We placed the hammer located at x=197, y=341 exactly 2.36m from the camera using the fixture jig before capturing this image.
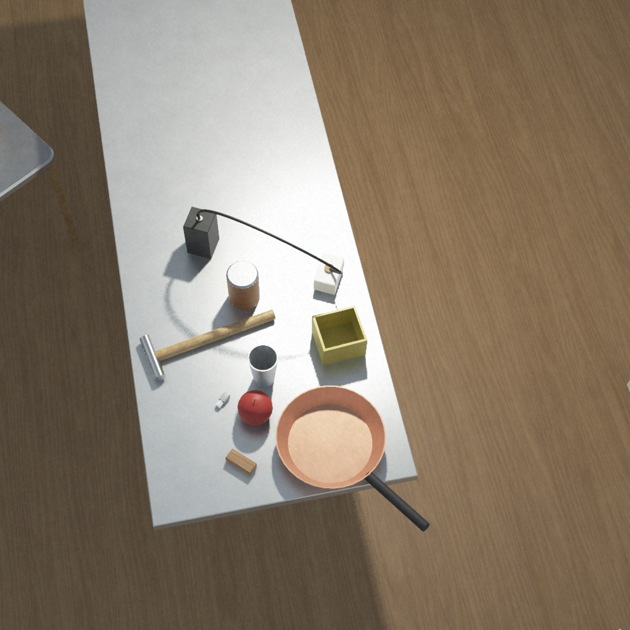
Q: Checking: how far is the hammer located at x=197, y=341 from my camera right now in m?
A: 2.36m
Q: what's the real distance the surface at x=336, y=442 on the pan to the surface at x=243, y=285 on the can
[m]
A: 0.41m
